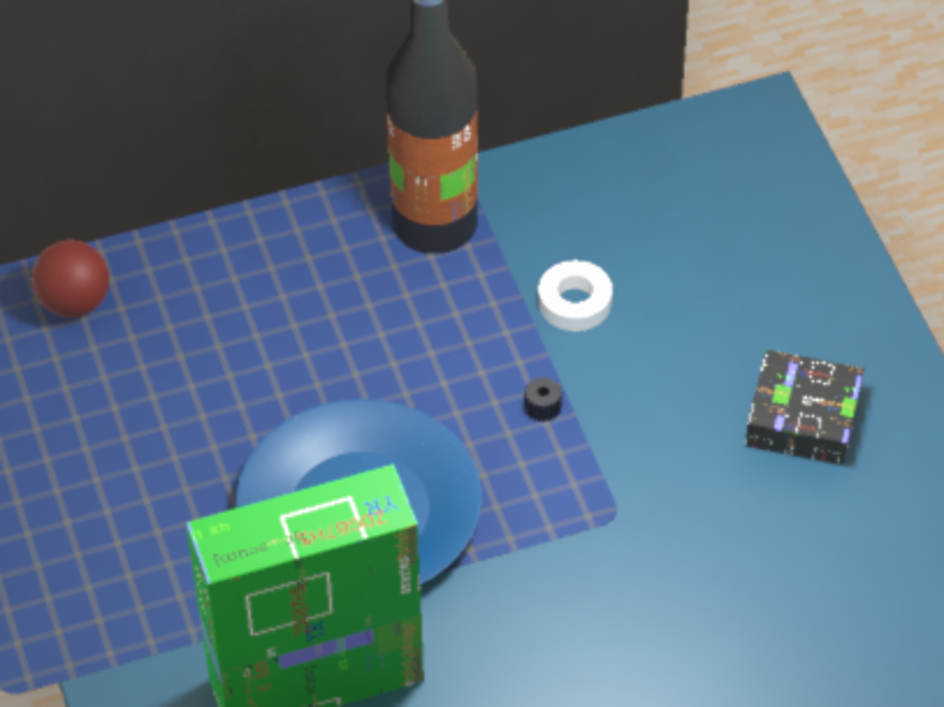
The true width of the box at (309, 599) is 0.17 m.
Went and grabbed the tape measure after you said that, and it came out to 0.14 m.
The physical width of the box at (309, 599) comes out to 0.14 m.
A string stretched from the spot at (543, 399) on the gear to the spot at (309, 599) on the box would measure 0.31 m.
